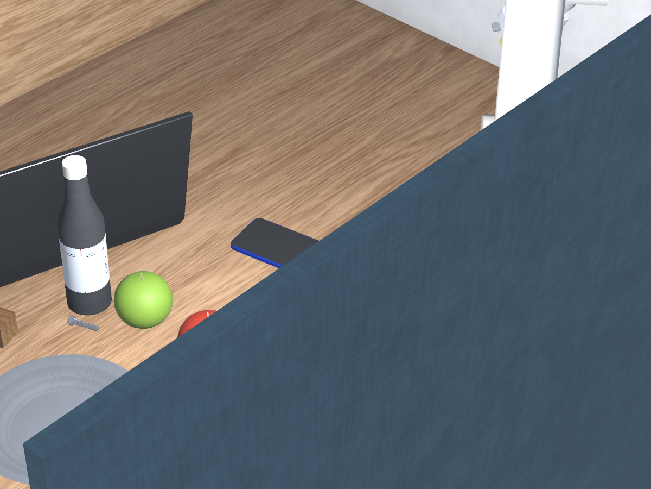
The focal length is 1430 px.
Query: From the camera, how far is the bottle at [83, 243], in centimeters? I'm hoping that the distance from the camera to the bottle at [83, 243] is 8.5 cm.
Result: Around 183.7 cm
